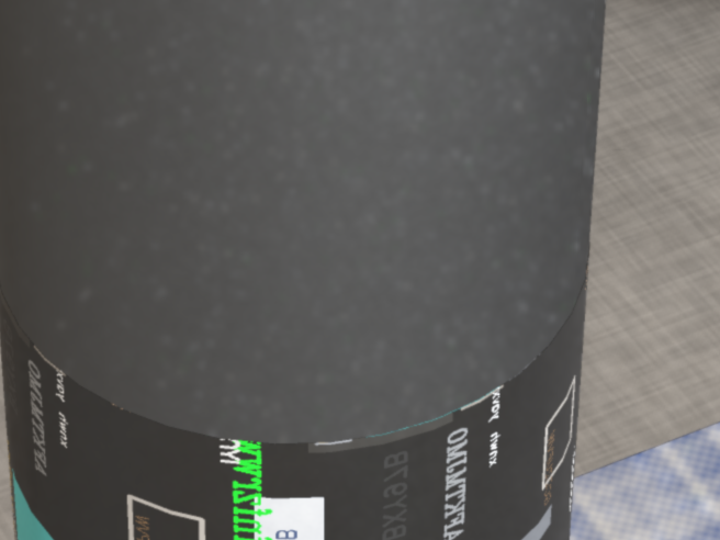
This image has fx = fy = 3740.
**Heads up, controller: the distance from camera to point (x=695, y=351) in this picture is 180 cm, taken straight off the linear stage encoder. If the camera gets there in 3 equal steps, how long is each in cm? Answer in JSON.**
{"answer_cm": 60}

